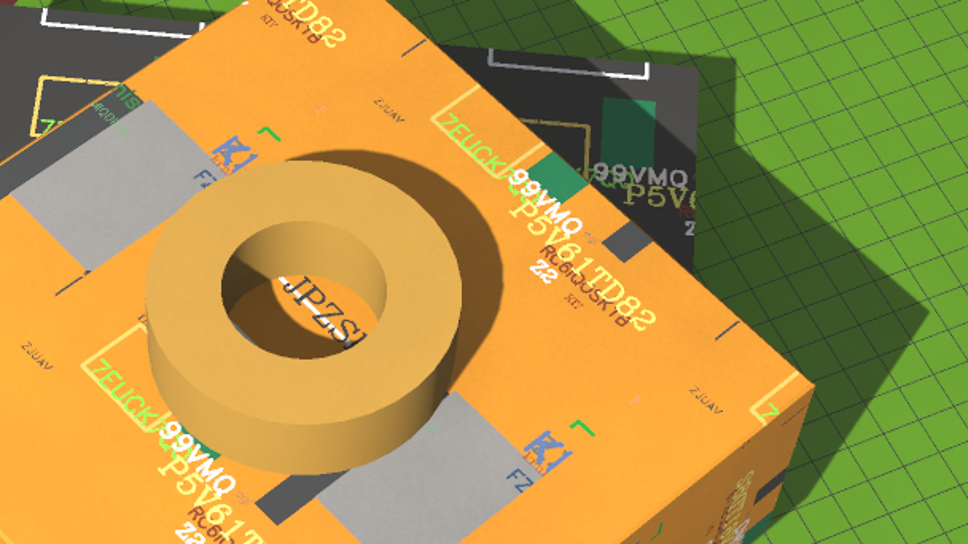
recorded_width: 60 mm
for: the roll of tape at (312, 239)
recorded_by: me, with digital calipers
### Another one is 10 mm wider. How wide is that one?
70 mm

